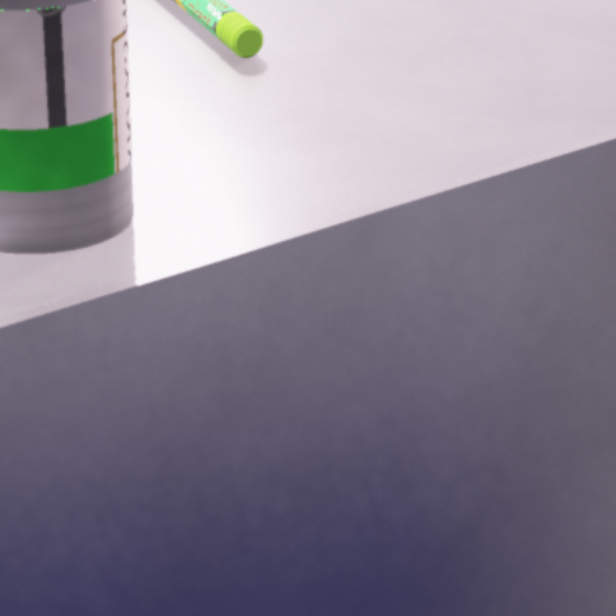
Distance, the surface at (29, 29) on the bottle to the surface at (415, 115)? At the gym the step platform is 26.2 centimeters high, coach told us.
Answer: 13.3 centimeters
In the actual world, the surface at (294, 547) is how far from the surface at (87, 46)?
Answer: 13.5 centimeters
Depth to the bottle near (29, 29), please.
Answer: 55.6 centimeters
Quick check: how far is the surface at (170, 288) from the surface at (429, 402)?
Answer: 9.1 centimeters
